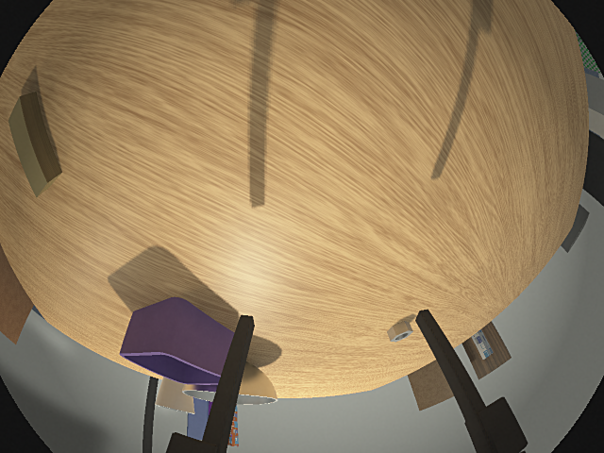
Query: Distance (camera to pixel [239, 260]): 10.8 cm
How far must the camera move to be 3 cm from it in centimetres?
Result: That comes to 7.8 cm.
